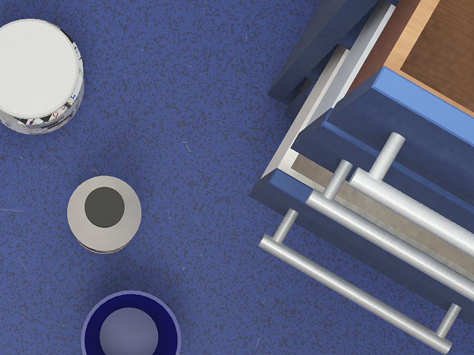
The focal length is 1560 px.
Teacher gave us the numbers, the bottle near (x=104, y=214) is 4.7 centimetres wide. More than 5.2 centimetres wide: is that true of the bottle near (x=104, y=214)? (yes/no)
No.

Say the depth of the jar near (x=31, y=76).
103 centimetres.

